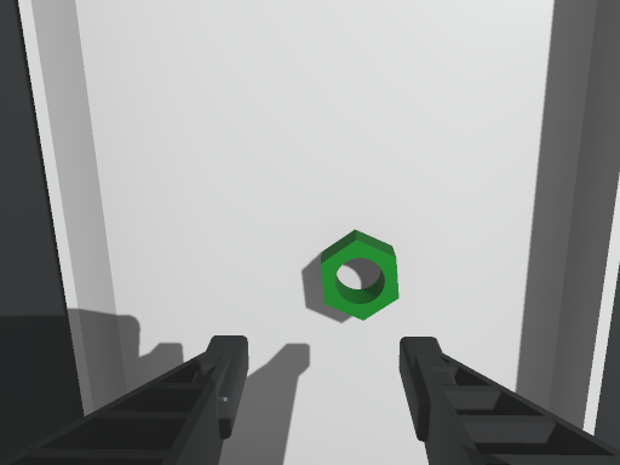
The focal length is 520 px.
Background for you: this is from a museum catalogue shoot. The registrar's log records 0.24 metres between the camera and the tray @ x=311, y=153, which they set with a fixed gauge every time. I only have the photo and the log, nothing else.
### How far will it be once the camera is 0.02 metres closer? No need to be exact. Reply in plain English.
That would be 0.22 metres.

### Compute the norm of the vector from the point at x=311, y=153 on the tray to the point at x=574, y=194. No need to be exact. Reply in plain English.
The segment joining the point at x=311, y=153 on the tray and the point at x=574, y=194 has a length of 0.12 metres.

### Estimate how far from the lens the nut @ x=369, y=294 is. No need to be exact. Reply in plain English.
Seen from the camera, the nut @ x=369, y=294 lies at a depth of 0.25 metres.

